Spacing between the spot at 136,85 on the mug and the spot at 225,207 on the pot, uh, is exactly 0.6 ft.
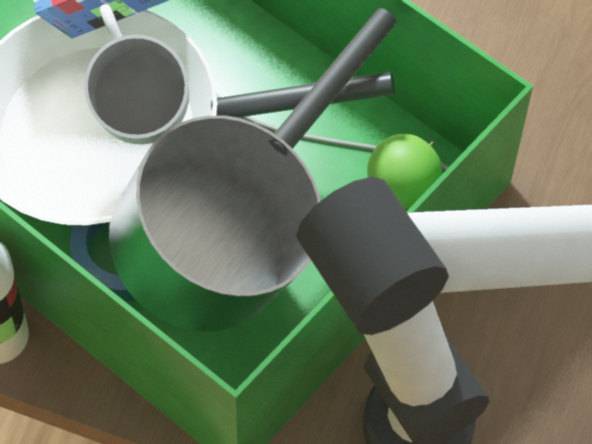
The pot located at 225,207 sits 7.3 ft from the camera.
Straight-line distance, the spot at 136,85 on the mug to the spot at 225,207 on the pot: 0.6 ft.
